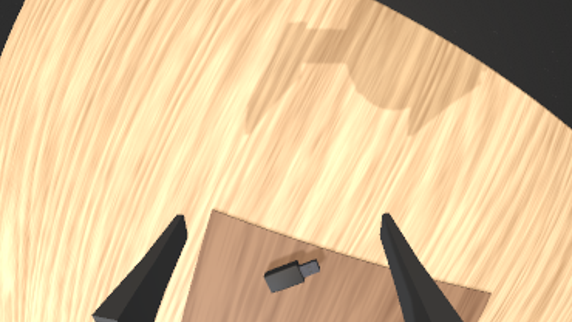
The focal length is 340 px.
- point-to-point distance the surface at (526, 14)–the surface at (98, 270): 1504 mm.
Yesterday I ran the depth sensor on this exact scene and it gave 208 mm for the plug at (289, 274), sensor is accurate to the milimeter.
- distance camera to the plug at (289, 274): 208 mm.
